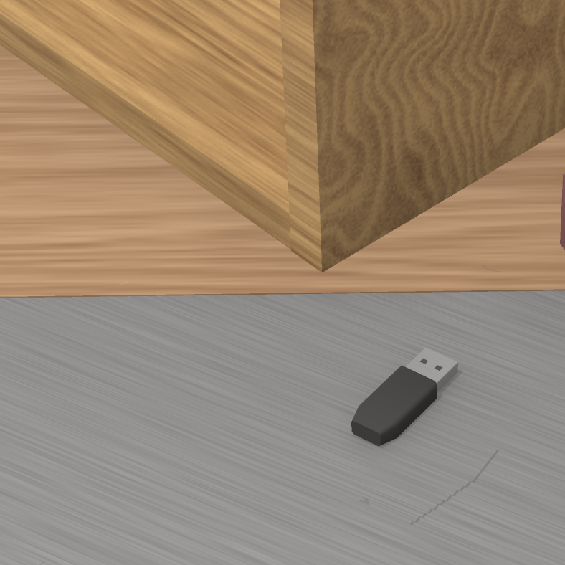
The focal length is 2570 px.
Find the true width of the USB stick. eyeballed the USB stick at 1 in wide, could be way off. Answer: 0.6 in.
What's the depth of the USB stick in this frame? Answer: 29.9 in.
